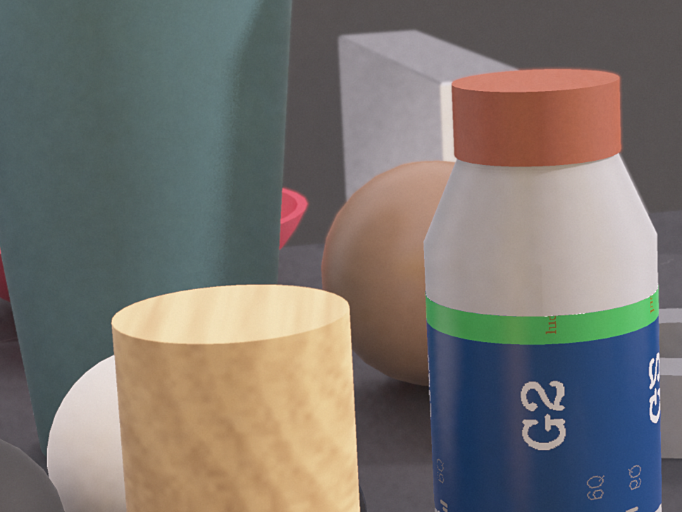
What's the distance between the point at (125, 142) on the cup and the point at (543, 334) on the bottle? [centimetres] 11.9 cm.
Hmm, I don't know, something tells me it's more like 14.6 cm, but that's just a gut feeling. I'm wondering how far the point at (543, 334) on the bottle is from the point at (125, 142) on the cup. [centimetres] 11.9 cm.
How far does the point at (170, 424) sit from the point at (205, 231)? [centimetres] 17 cm.
